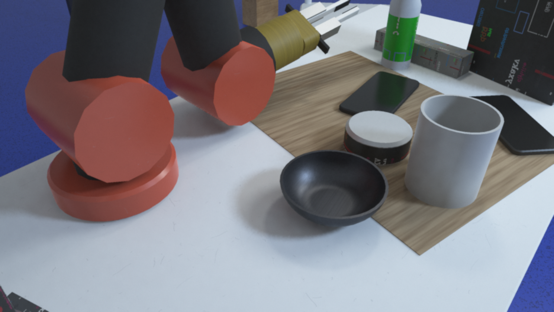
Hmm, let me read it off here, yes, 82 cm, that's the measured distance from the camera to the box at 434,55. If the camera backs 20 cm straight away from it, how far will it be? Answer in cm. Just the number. 102
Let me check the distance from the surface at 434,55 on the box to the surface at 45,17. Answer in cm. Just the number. 330.2
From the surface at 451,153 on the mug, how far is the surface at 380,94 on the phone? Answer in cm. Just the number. 27.7
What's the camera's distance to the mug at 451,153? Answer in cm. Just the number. 47.5
